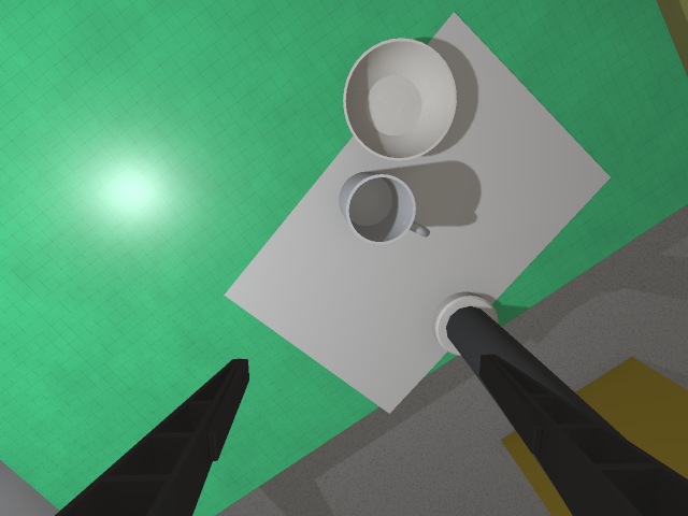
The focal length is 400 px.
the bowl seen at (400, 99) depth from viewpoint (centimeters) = 48.5
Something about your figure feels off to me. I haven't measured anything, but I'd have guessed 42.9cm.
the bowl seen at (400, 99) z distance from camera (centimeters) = 48.5
